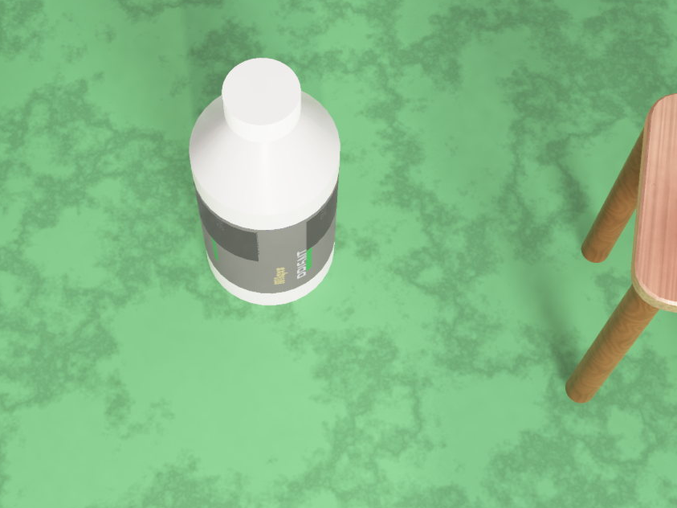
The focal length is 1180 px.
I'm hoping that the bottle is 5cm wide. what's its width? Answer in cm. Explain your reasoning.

Distance from the camera ≈ 48.4 cm
Edges: (193, 181), (337, 181)
Size in pixels = 337 − 193 = 144 px
Physical size = distance from the camera × size in pixels ÷ focal length = 48.4 × 144 ÷ 1180 = 5.9 cm
